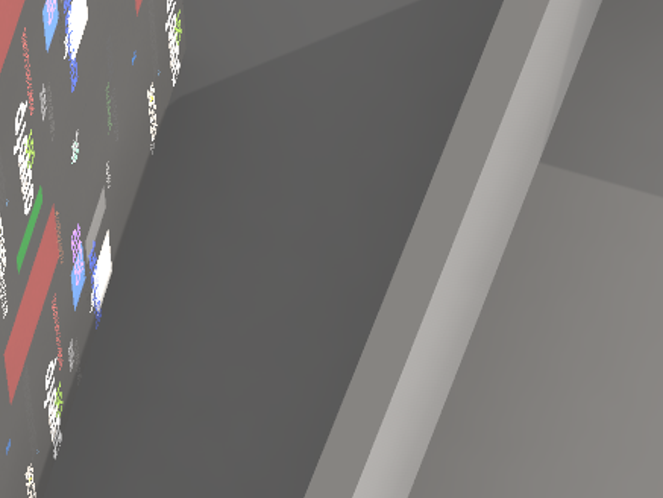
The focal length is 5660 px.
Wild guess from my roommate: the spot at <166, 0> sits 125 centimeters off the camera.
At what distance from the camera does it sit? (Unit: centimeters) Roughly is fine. 95
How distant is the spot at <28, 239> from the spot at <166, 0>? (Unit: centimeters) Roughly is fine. 9
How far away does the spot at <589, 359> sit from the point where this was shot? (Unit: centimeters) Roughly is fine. 94
